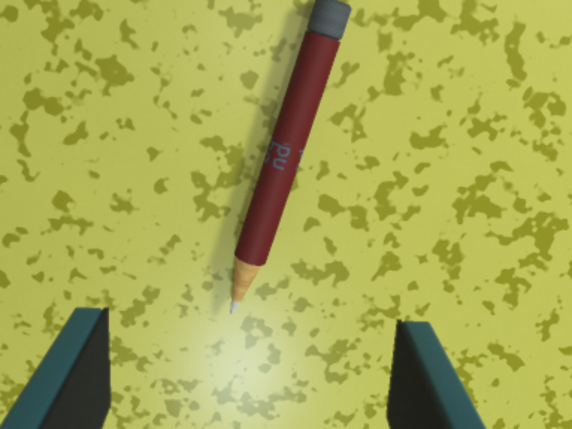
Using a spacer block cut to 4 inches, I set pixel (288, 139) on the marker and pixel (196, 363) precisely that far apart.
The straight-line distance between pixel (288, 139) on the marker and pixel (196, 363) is 4 inches.
